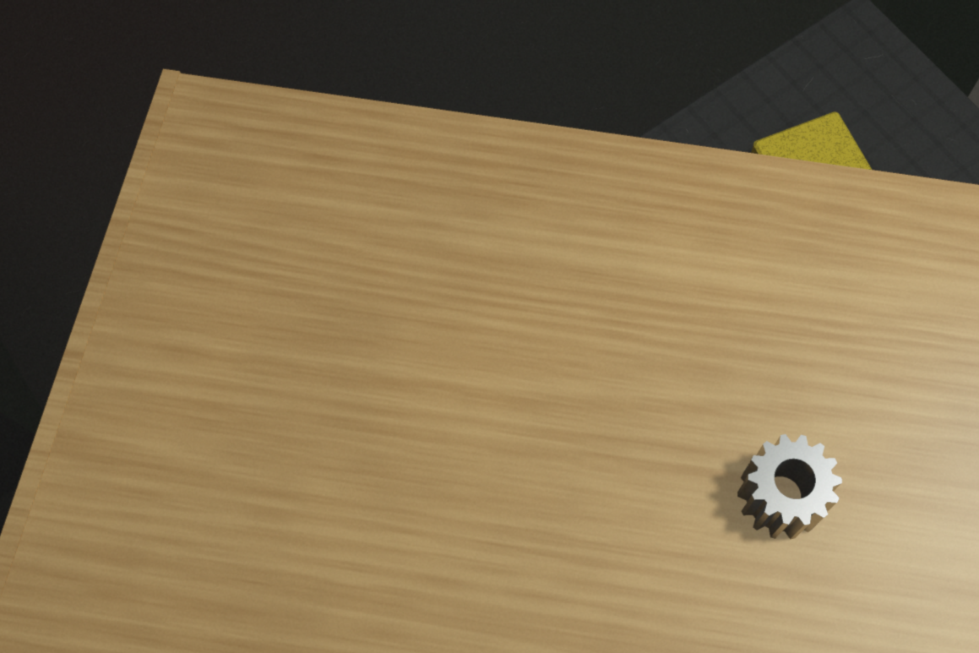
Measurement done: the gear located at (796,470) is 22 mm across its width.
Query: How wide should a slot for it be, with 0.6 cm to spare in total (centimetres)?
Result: 2.8 cm.
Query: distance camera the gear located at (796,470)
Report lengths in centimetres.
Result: Approx. 28.2 cm.
